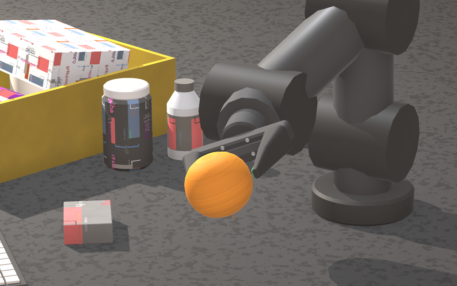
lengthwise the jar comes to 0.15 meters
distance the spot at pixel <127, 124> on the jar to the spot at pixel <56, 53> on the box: 0.17 meters.
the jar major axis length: 0.15 meters.
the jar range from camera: 2.72 meters.
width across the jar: 0.08 meters.
